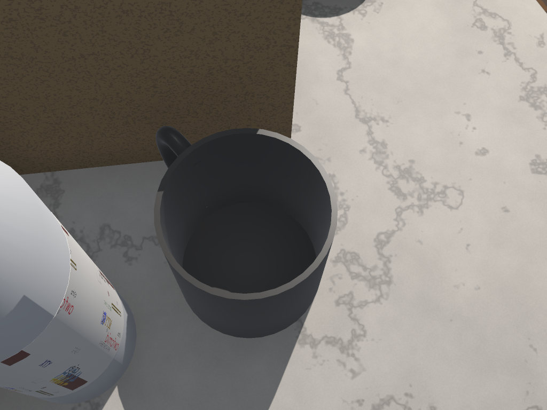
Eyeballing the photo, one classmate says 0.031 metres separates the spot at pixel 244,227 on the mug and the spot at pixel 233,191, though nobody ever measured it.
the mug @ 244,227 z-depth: 0.43 metres
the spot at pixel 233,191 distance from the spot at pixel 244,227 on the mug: 0.028 metres
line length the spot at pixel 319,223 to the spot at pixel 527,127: 0.183 metres
